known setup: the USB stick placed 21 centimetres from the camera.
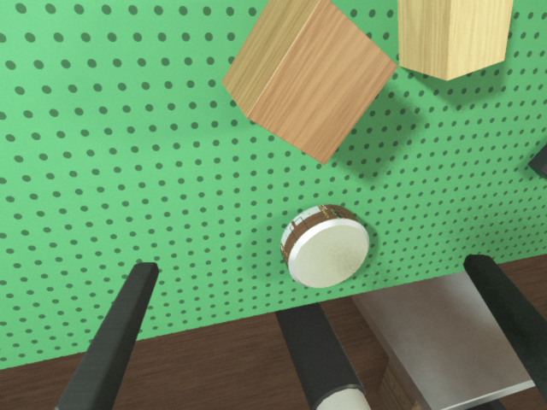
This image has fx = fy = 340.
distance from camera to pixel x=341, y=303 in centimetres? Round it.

Approximately 191 centimetres

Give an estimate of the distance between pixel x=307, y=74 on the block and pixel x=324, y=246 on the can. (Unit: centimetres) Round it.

Approximately 18 centimetres

